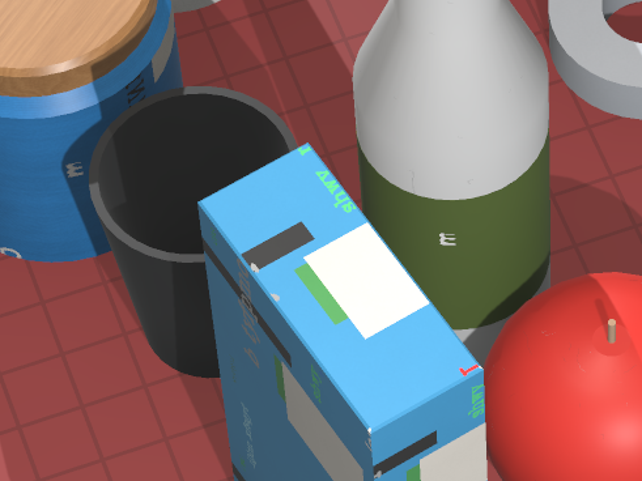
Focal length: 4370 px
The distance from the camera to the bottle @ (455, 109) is 1.31 metres.
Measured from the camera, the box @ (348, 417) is 1.24 metres away.
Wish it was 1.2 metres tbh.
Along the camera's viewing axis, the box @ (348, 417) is 1.24 metres out.
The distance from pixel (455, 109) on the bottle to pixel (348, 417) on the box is 0.12 metres.
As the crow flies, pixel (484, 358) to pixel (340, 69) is 0.14 metres.
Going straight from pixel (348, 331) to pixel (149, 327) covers 0.19 metres.
